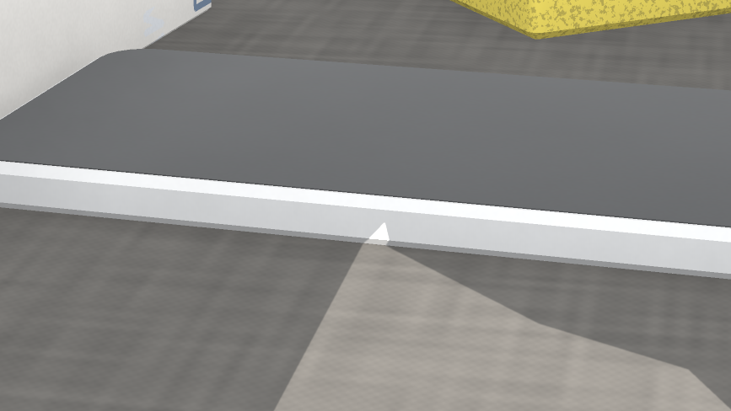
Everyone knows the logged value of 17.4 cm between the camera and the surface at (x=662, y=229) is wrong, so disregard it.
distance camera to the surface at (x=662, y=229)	24.6 cm
